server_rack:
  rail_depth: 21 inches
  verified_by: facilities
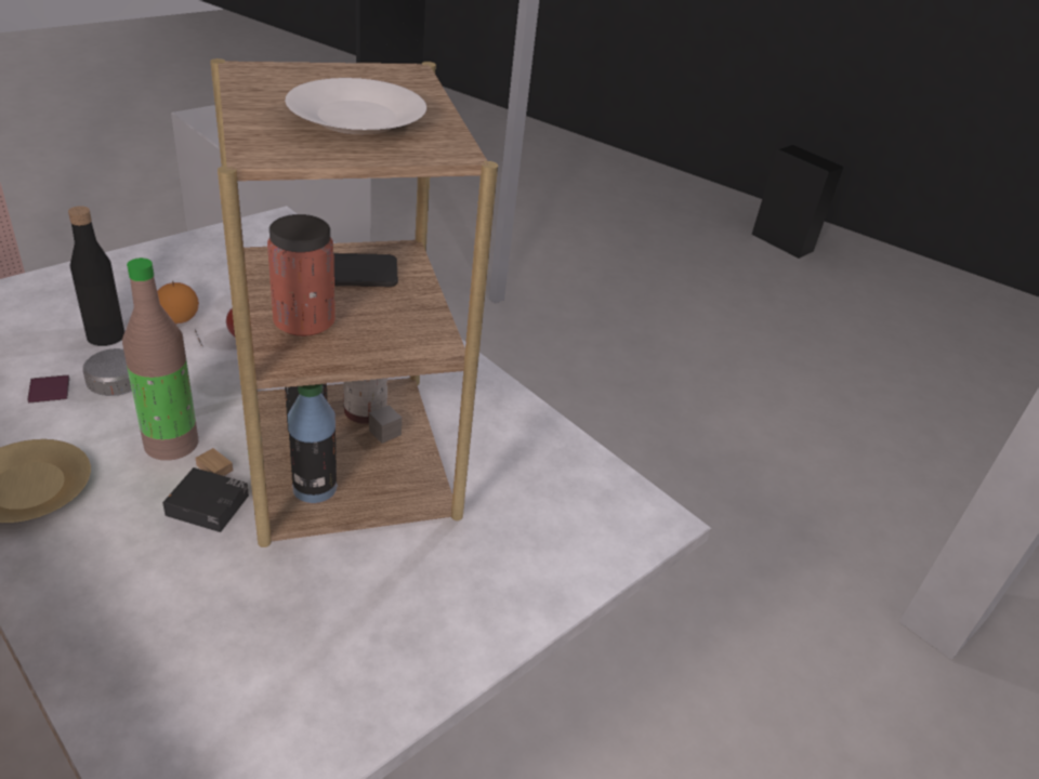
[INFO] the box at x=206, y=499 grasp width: 4 inches
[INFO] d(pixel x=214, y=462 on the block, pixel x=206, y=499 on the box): 3 inches
